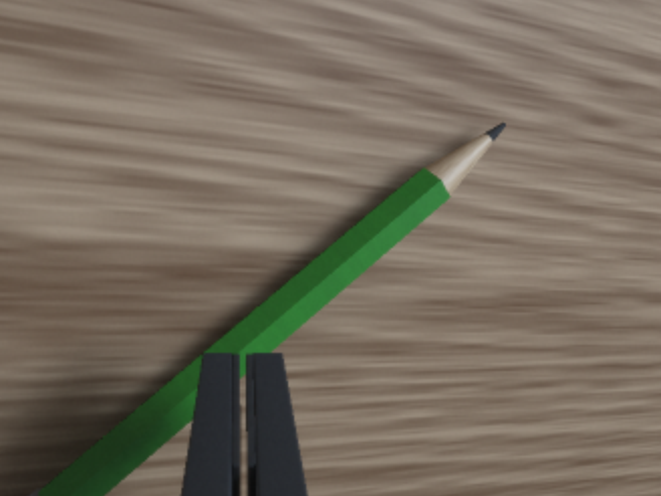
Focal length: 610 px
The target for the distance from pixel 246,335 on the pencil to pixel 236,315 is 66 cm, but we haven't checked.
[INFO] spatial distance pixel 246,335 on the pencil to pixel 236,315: 0.8 cm
